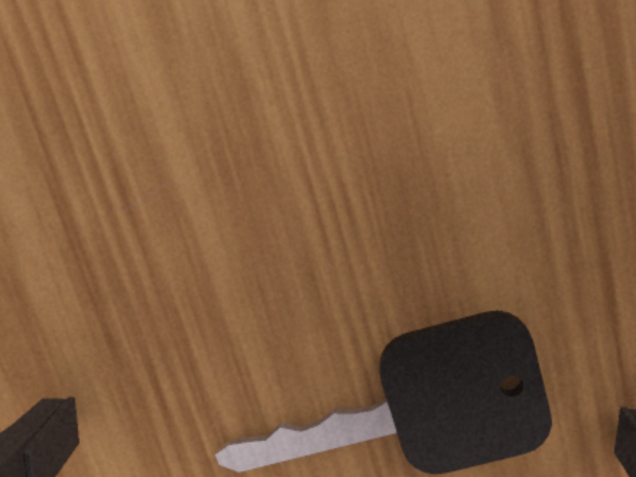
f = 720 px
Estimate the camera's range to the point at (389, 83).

Maybe 11.5cm.

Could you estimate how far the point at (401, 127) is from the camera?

Maybe 11.6cm.

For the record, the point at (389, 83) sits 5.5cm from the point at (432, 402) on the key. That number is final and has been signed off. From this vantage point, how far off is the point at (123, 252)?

The camera is 12.6cm from the point at (123, 252).

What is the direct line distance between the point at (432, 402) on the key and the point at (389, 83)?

Straight line: 5.5cm.

